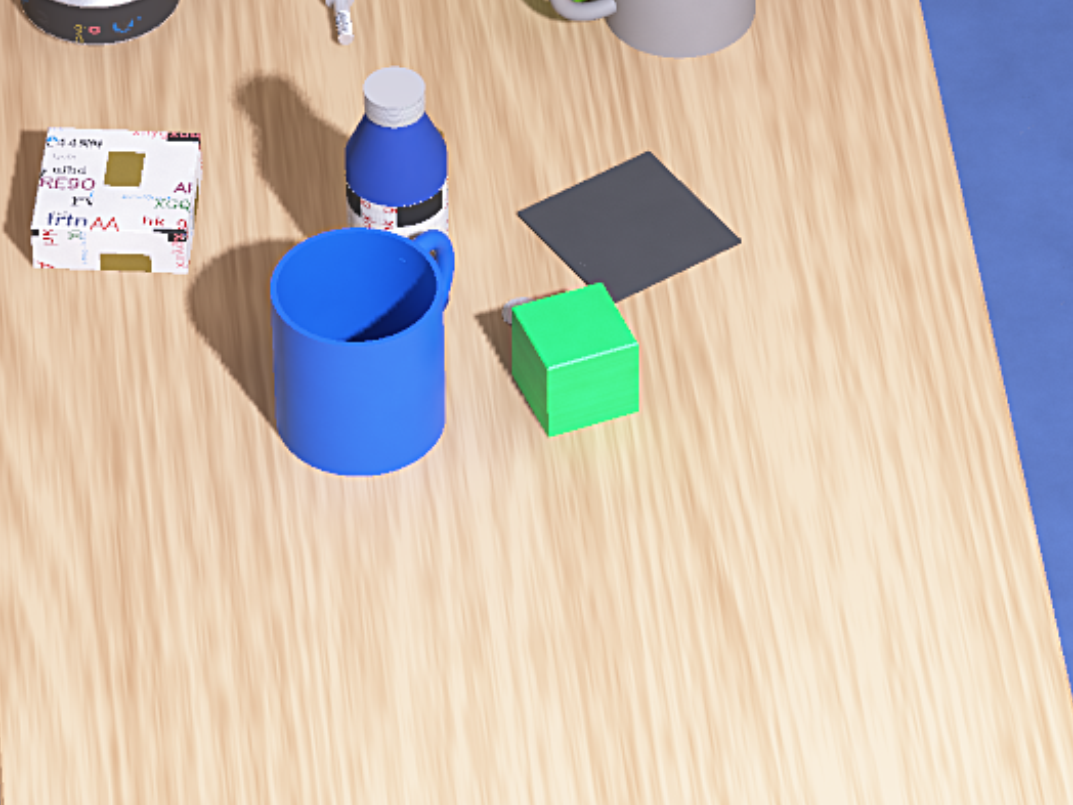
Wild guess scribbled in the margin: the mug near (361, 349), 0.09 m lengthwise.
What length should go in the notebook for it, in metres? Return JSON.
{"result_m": 0.12}
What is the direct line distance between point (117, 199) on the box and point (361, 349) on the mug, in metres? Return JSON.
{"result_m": 0.22}
